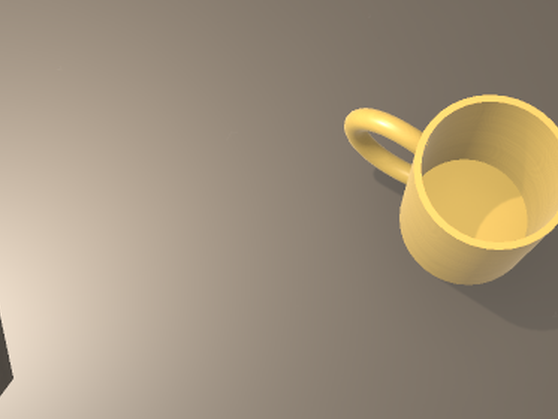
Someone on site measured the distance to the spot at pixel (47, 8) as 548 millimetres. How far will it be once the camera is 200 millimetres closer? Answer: 348 millimetres.
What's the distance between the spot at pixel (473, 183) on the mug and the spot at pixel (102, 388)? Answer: 246 millimetres.
